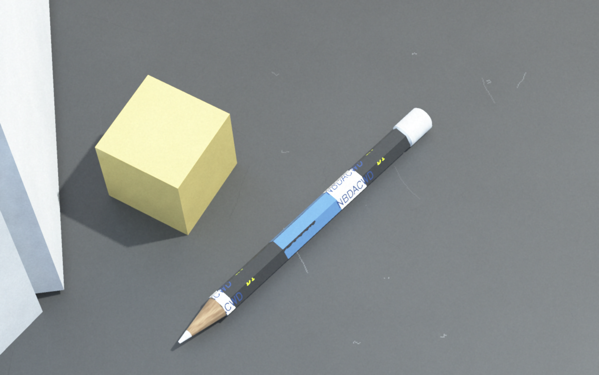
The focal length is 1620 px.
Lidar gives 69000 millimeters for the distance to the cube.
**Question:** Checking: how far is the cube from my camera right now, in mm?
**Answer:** That 69000 millimeters doesn't fit this picture. I'd estimate 625 millimeters.

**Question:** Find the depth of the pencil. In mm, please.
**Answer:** Depth: 640 millimeters.

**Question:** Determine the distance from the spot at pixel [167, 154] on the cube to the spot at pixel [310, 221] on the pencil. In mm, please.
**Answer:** It's about 63 millimeters.

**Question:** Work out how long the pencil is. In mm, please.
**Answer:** 138 millimeters or so.

